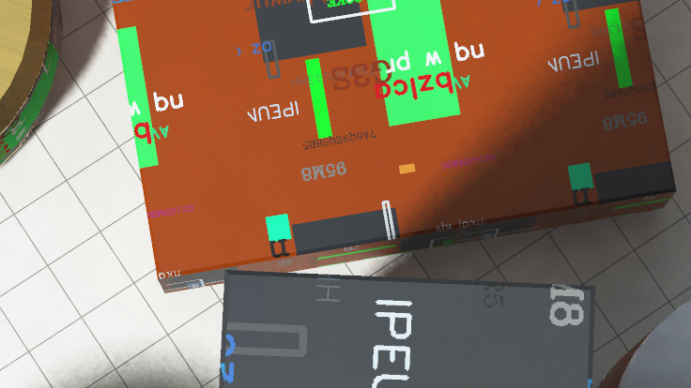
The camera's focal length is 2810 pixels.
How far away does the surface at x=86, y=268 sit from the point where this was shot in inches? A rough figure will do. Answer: 26 inches
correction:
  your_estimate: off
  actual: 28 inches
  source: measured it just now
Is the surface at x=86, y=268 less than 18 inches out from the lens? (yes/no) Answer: No
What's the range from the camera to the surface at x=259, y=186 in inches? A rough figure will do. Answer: 27 inches
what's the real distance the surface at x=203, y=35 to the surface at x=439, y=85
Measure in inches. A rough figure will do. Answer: 2 inches
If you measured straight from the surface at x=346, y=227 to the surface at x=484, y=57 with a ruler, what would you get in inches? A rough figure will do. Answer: 2 inches
